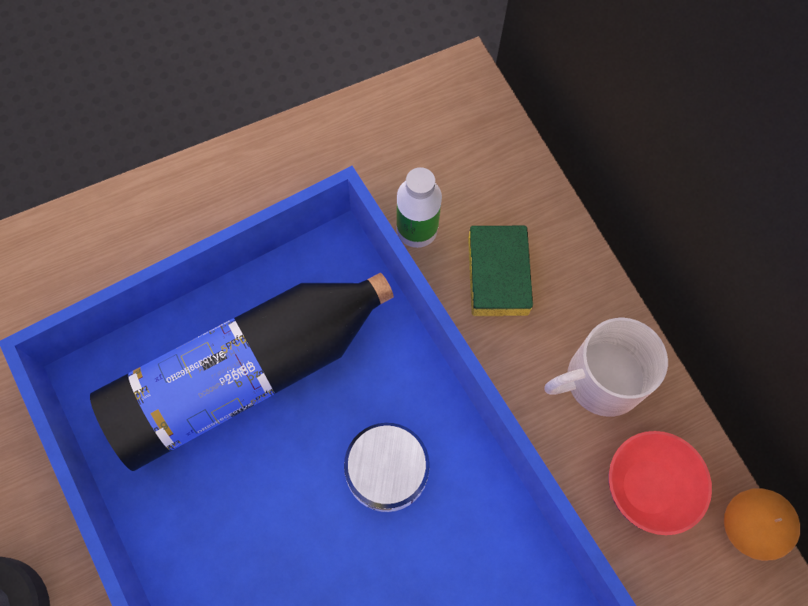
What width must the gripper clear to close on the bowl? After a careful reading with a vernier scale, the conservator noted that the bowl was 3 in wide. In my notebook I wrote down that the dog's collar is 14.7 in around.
3 in.
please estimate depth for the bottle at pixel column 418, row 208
~25.5 in.
